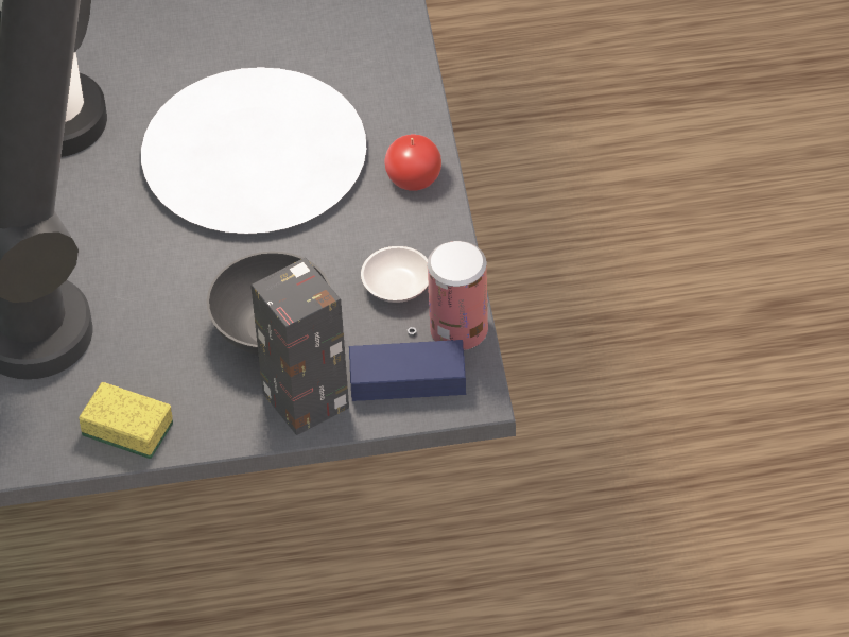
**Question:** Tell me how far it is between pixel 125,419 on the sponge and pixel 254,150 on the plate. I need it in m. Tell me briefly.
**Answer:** It's about 0.45 m.

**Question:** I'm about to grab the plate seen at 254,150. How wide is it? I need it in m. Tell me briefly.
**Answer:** Around 0.27 m, I'd say.

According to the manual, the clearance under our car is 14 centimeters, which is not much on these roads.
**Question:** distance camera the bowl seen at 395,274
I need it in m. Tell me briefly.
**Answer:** About 3.75 m.

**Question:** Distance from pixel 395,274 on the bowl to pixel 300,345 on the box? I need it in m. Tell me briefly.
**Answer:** That's roughly 0.28 m.

